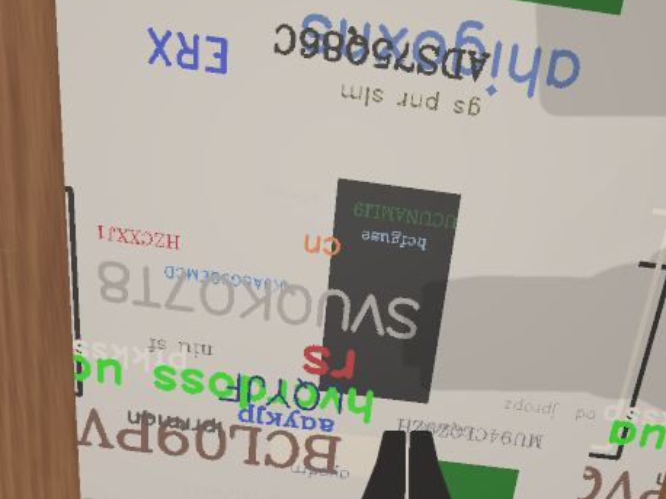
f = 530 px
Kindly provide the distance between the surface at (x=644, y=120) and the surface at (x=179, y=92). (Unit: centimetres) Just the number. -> 13.7
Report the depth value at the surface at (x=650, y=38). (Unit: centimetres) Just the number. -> 14.5
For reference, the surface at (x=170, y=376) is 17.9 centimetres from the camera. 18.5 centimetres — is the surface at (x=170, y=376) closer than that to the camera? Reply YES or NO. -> YES.
